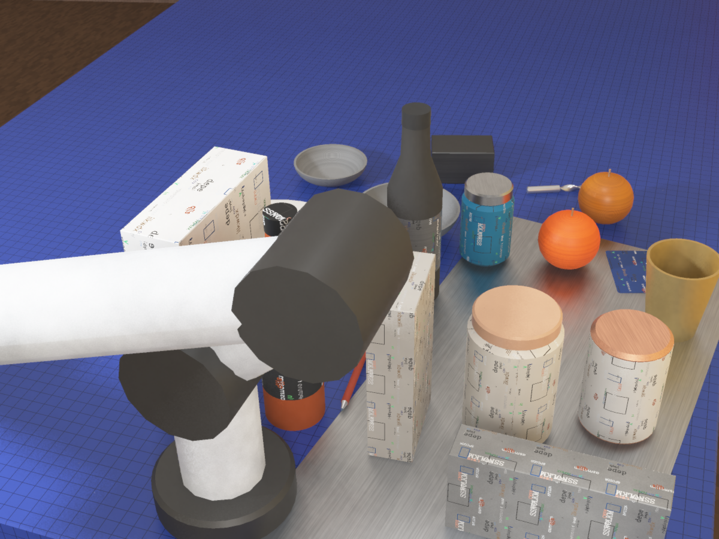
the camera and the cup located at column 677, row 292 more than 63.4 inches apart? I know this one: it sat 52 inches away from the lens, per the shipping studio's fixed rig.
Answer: no
